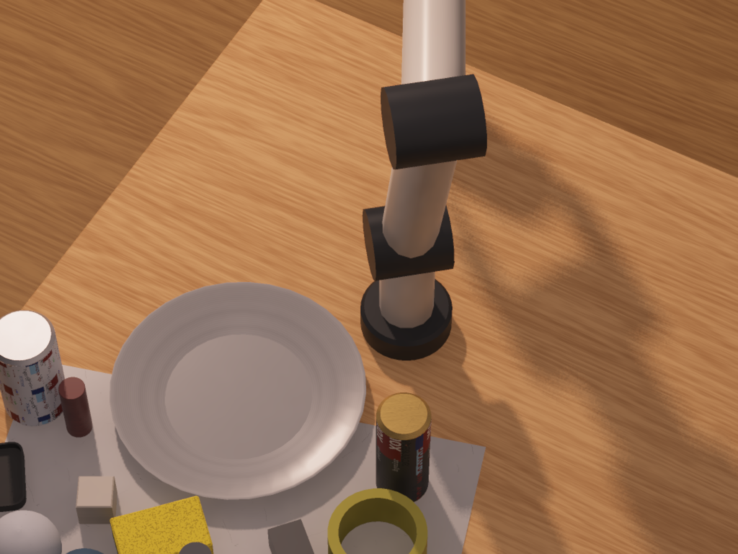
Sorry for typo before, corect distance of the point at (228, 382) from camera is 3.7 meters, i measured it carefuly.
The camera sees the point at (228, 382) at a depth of 3.7 meters.
